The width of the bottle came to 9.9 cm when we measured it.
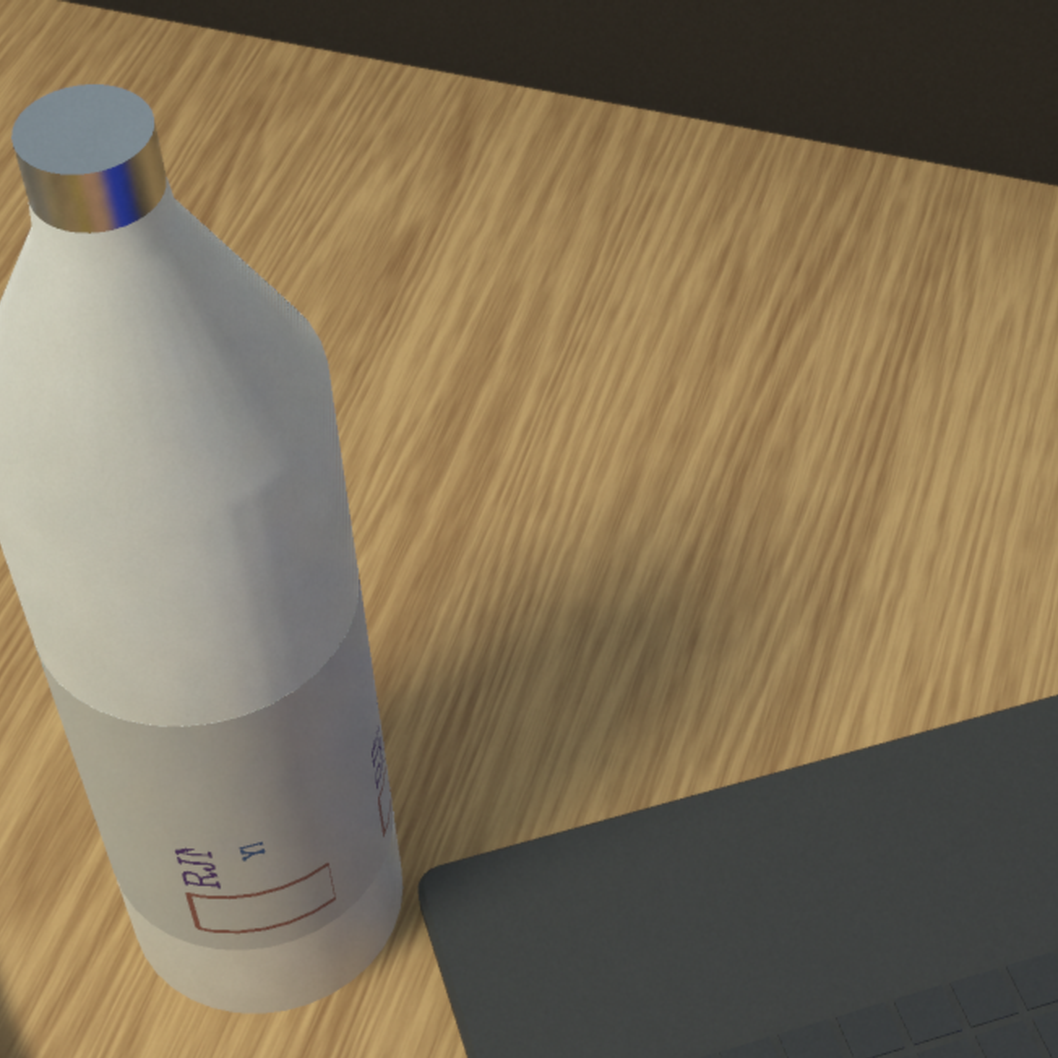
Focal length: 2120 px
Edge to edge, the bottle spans 9.9 cm.
